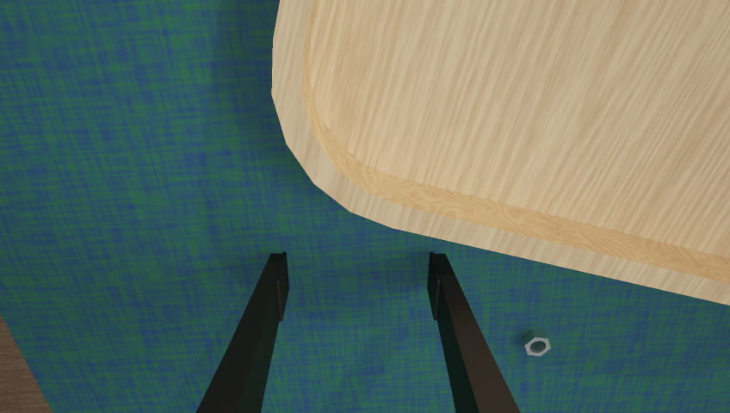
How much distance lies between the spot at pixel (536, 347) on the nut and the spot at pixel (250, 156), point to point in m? About 0.139 m.
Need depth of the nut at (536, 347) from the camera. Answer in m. About 0.205 m.
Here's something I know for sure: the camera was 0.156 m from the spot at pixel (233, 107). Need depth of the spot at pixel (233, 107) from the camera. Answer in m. 0.156 m.
